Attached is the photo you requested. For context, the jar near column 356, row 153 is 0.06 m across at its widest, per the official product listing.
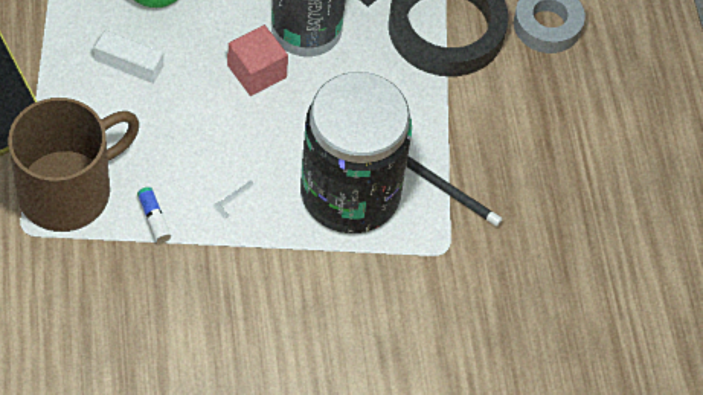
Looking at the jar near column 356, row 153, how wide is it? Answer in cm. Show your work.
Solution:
Real span ≈ 6.0 cm, as given
Answer: 6.0 cm
